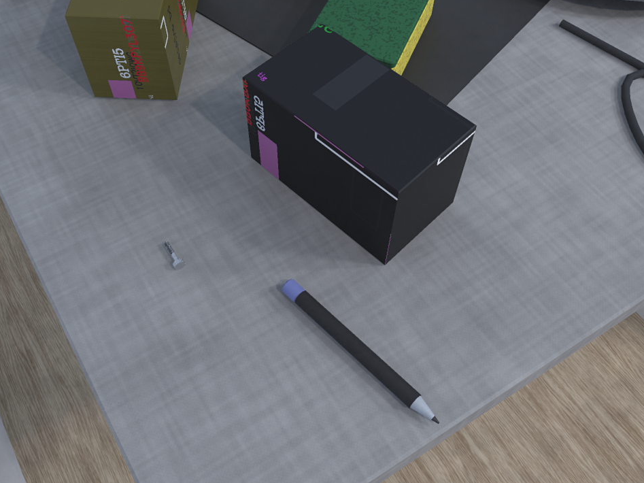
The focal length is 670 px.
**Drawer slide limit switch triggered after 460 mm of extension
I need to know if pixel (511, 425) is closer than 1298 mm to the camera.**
yes

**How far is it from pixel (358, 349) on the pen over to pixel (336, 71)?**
Estimated: 165 mm.

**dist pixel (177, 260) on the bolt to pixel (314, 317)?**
My estimate is 92 mm.

